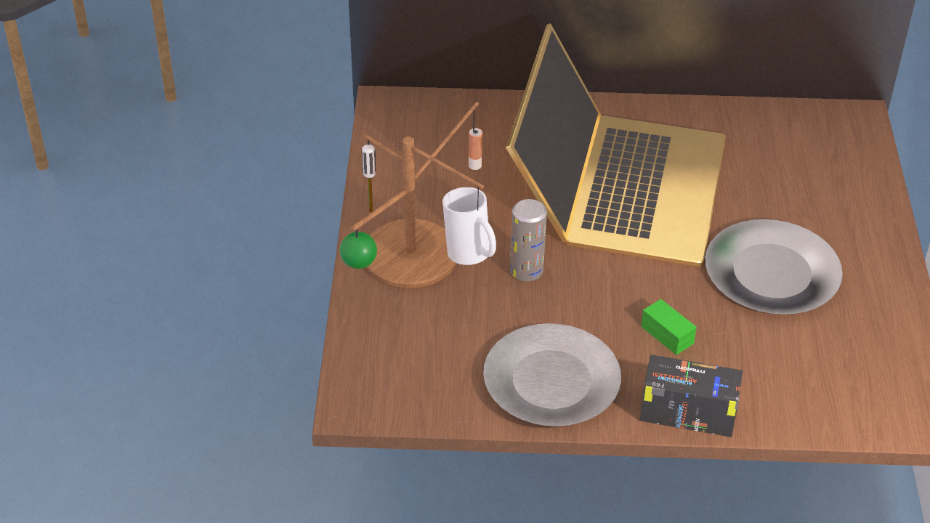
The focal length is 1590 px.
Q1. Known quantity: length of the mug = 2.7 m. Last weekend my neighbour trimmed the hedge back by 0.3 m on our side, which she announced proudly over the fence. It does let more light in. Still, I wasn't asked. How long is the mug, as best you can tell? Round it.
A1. About 0.1 m, going by the photo. Is 2.7 m a typo?

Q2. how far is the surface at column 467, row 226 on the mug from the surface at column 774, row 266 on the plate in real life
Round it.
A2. 0.5 m

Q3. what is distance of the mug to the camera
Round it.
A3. 2.4 m

